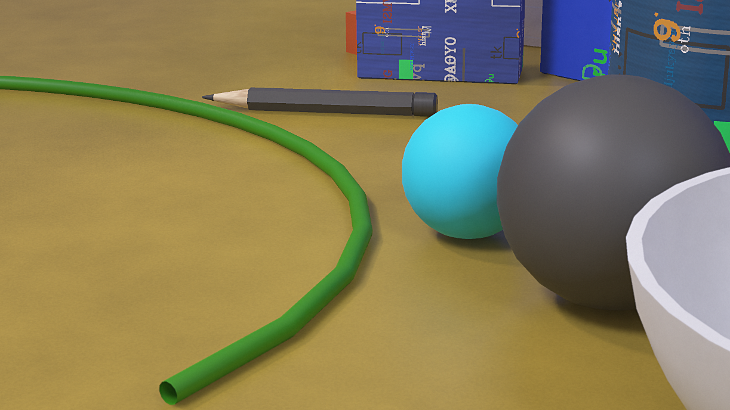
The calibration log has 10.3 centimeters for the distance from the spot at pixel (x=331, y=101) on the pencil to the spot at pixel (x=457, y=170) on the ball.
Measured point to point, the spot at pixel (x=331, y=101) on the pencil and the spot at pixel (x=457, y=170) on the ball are 10.3 centimeters apart.
